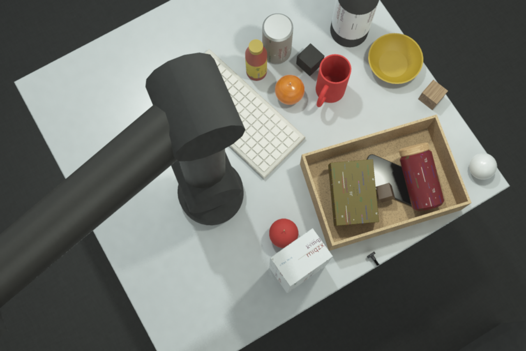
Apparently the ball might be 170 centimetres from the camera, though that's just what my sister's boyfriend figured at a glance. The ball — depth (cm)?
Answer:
141 centimetres
